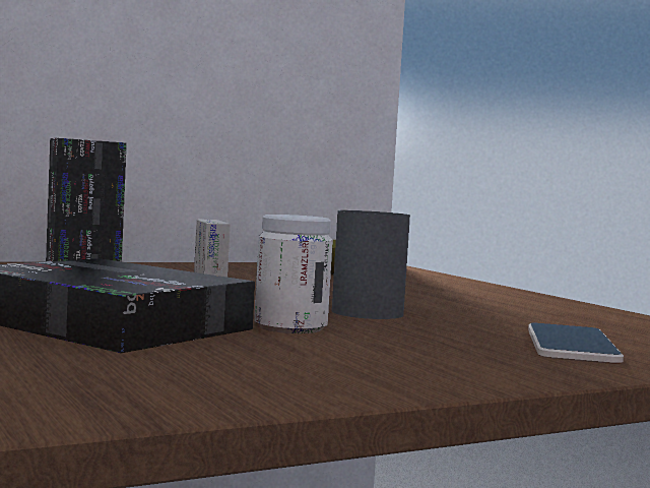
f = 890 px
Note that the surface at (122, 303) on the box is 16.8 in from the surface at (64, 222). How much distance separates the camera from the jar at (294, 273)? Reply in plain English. The range from the camera to the jar at (294, 273) is 32 in.
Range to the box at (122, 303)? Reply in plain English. Relative to the camera, the box at (122, 303) sits at a depth of 27.2 in.
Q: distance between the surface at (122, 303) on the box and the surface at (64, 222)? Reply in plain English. The Euclidean distance from the surface at (122, 303) on the box to the surface at (64, 222) measures 16.8 in.
